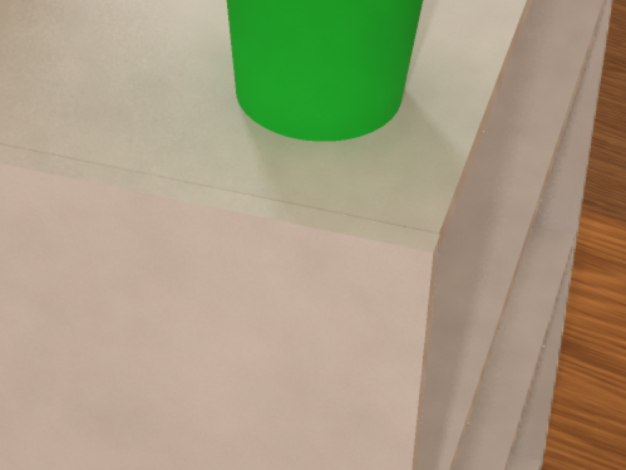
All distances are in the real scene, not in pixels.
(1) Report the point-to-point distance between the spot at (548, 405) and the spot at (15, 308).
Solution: 59 cm
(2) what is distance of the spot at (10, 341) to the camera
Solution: 69.3 cm
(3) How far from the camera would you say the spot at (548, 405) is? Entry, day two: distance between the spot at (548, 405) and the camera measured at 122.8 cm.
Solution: 122.8 cm
